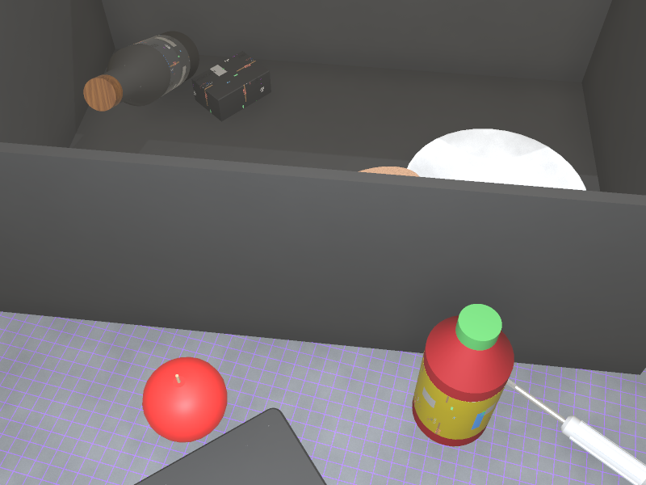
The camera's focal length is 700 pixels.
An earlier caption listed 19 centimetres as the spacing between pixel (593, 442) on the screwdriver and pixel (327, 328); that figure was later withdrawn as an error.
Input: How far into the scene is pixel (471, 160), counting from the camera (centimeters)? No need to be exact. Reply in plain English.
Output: The depth of pixel (471, 160) is 77 centimetres.
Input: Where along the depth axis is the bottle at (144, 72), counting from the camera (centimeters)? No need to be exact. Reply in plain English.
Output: Seen from the camera, the bottle at (144, 72) lies at a depth of 69 centimetres.
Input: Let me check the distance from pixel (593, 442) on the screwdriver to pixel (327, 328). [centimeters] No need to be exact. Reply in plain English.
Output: Taking depth into account, pixel (593, 442) on the screwdriver and pixel (327, 328) are 24 centimetres apart.
